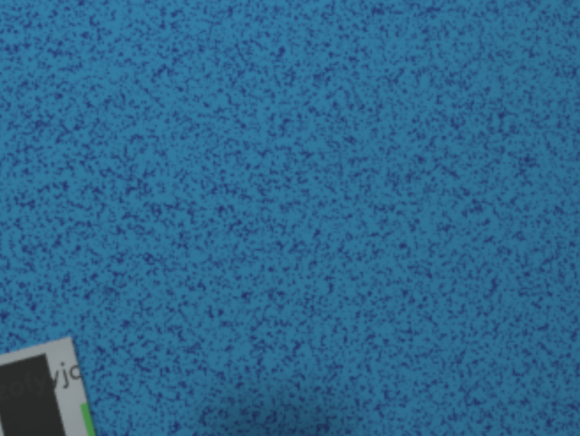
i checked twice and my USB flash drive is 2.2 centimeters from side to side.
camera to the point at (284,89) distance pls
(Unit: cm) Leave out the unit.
45.2
